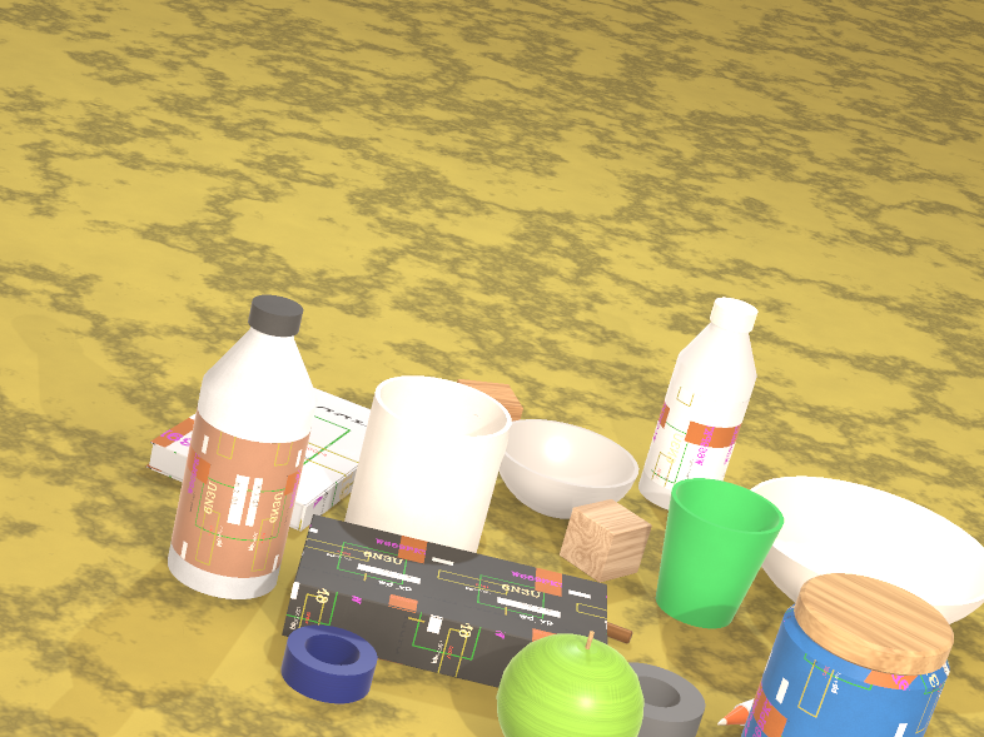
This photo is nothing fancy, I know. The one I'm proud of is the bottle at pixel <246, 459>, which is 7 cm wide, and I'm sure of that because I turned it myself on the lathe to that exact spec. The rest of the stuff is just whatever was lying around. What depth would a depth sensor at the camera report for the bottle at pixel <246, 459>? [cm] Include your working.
Actual size = 7.0 cm (as stated)
Endpoints: (192, 434), (303, 458)
Size in pixels = sqrt((303 - 192)^2 + (458 - 434)^2) = 114 px
Focal length ≈ 2060 px
Depth = focal length * actual size / size in pixels = 2060 * 7.0 / 114 = 126.5 cm
